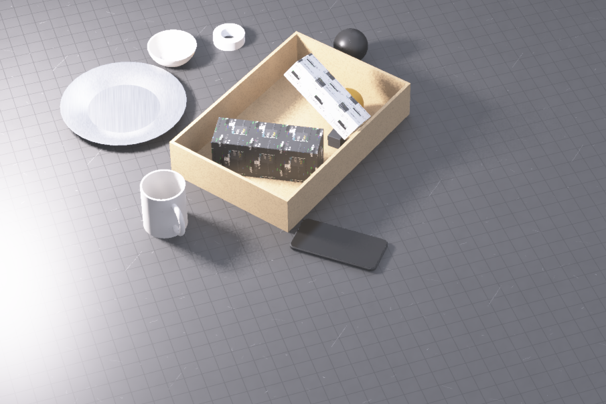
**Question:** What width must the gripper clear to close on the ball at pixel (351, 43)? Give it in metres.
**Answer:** About 0.06 metres

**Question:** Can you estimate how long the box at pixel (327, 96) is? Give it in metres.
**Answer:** About 0.16 metres

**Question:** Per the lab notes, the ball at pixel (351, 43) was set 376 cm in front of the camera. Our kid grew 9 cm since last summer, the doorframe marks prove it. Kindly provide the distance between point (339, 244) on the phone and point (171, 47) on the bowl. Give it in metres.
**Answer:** About 0.62 metres

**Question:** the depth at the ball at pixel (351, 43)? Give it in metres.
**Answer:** 3.76 metres

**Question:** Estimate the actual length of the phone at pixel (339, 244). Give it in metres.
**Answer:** About 0.16 metres

